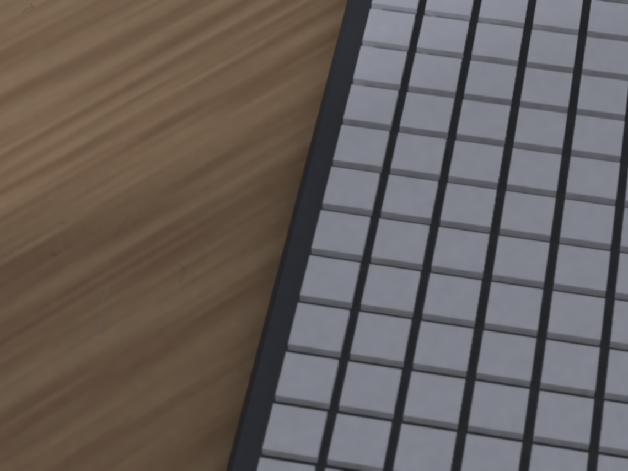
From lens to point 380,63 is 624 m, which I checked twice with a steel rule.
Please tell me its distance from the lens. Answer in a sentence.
624 m can't be right. It looks like about 624 mm.

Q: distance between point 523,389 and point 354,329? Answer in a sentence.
They're about 55 mm apart.

